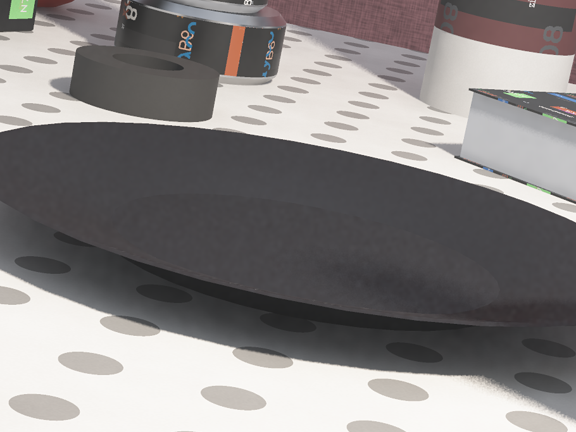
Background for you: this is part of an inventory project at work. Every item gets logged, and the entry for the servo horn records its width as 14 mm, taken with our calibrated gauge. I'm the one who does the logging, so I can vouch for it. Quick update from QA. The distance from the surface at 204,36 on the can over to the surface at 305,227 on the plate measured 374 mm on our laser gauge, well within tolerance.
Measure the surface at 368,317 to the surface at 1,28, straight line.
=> 597 mm
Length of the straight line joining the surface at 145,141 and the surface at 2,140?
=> 92 mm
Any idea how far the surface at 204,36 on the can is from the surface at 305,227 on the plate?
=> 374 mm
